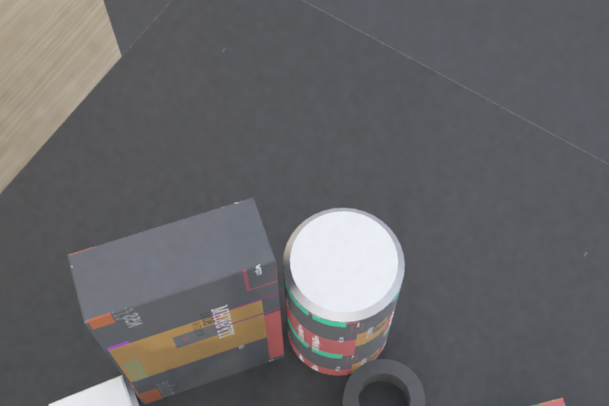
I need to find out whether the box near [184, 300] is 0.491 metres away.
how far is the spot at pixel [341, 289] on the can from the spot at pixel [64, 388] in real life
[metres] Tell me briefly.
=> The distance is about 0.213 metres.
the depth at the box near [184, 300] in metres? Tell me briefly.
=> Its depth is about 0.448 metres.
